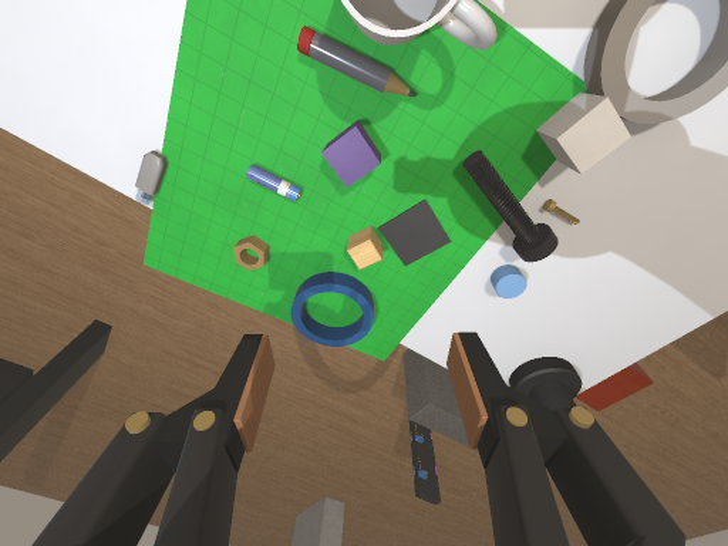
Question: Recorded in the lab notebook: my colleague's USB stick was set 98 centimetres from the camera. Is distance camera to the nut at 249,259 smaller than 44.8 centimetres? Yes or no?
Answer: Yes.

